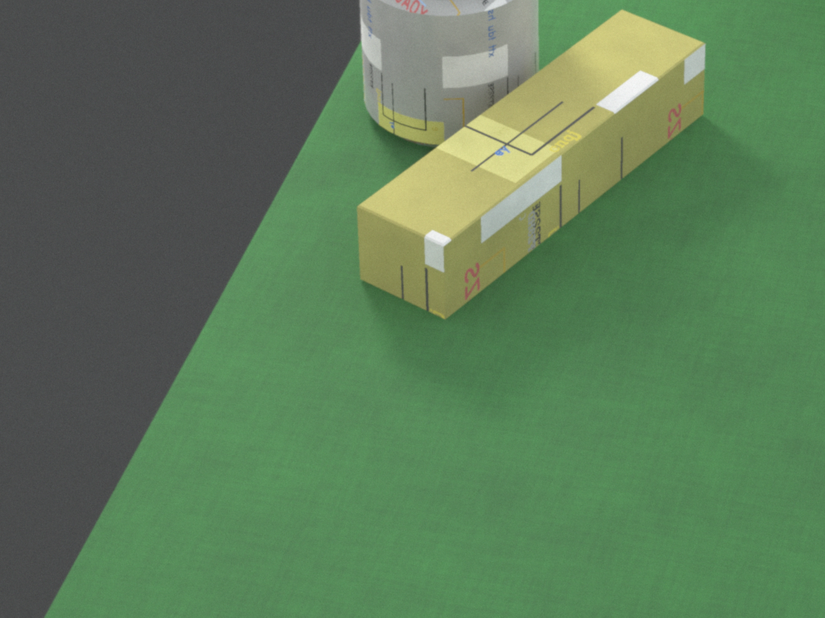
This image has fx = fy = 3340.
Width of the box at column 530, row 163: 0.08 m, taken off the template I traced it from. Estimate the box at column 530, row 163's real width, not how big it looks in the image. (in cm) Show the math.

Actual size = 8.0 cm (from the question)
No estimate is needed, so the answer is 8.0 cm.
